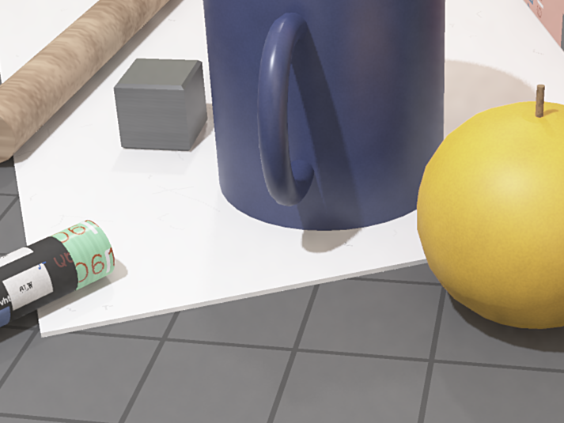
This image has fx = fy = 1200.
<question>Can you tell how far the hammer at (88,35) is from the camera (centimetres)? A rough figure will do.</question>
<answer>approx. 57 centimetres</answer>
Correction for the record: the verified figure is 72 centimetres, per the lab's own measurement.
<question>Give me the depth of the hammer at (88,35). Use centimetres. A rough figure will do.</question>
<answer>72 centimetres</answer>
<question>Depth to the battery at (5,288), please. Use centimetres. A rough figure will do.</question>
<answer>approx. 49 centimetres</answer>
